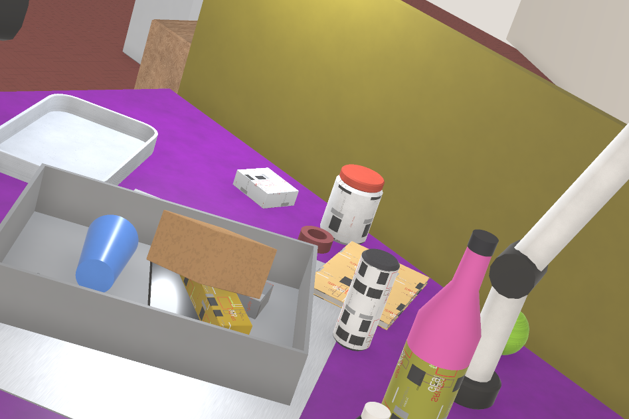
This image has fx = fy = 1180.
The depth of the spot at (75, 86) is 13.2 feet.
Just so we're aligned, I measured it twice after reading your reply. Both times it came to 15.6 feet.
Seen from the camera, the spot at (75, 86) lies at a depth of 15.6 feet.
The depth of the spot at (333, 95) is 7.9 feet.
